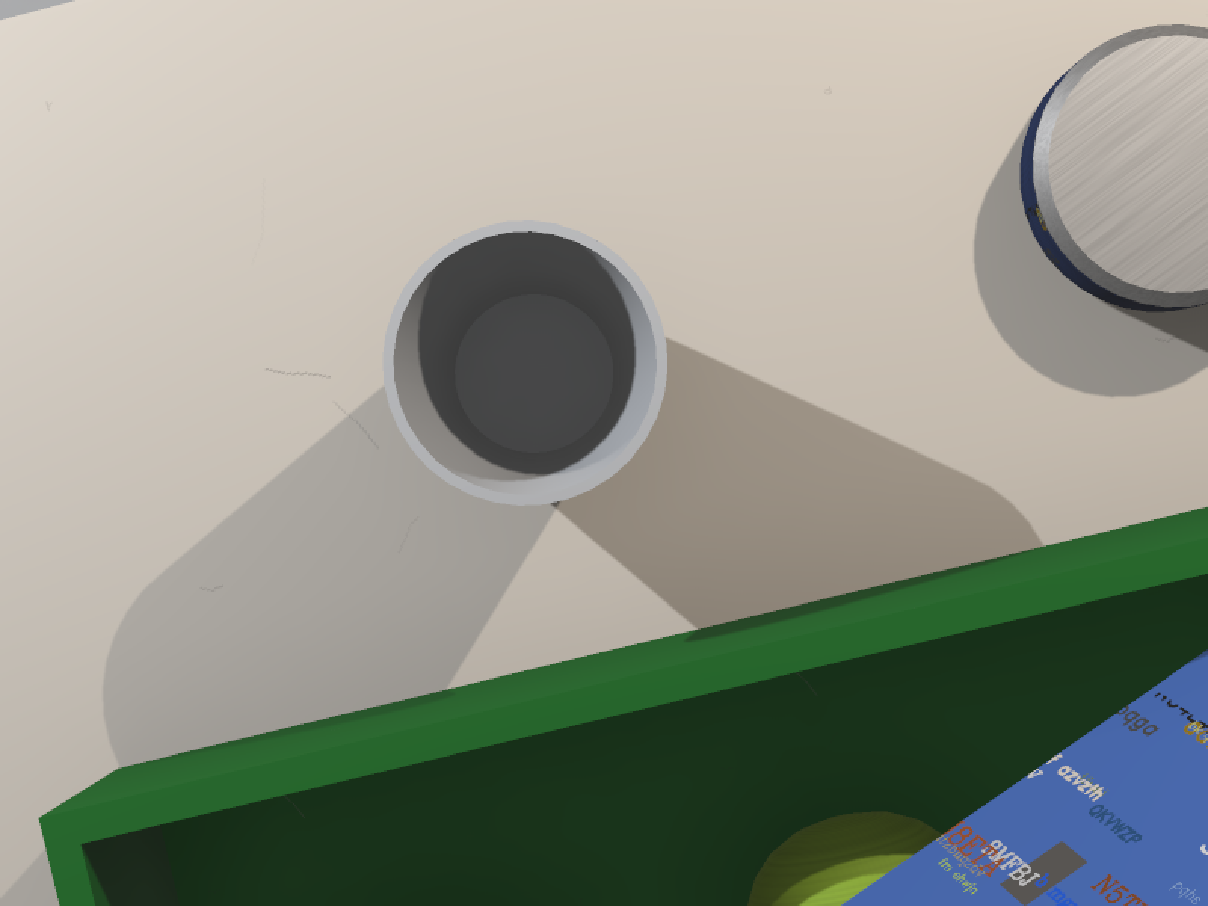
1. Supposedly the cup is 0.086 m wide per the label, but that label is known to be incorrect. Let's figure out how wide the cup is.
roughly 0.078 m
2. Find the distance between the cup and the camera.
roughly 0.856 m
